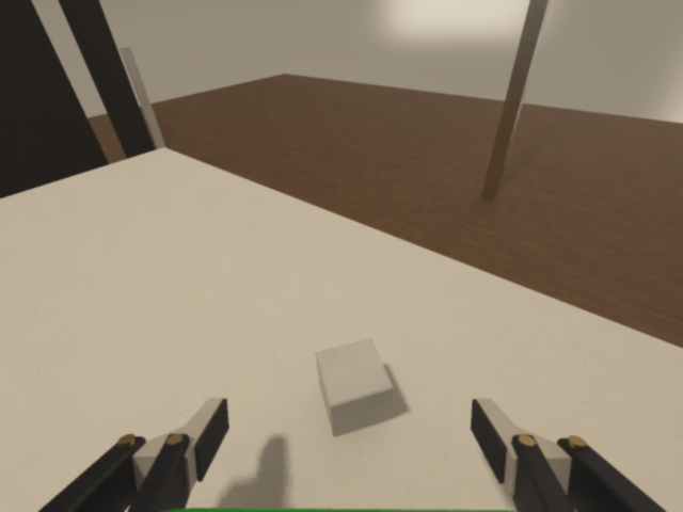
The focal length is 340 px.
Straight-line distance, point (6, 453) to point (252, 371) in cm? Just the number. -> 11.7
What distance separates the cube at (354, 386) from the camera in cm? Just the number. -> 15.1
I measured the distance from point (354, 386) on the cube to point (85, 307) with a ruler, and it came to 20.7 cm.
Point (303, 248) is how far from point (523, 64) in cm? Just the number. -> 185.3
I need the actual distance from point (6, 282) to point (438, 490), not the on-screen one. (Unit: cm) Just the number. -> 33.5
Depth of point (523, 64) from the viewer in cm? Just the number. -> 161.6
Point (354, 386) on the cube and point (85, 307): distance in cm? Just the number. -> 20.7
